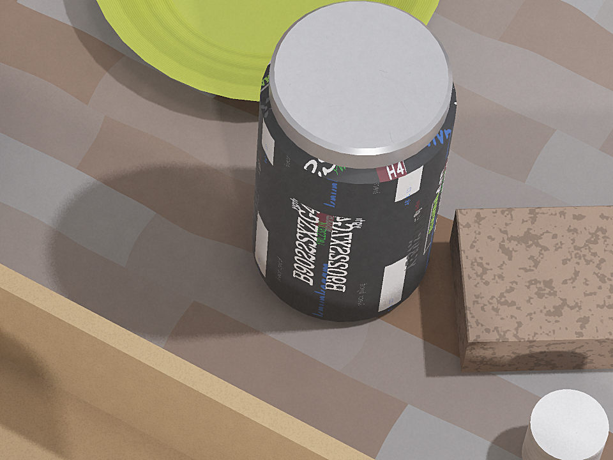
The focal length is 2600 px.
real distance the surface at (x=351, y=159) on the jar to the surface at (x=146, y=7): 23.4 cm
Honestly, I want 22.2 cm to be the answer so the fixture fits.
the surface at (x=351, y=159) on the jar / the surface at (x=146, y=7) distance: 23.4 cm
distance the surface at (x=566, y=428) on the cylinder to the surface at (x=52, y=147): 28.8 cm
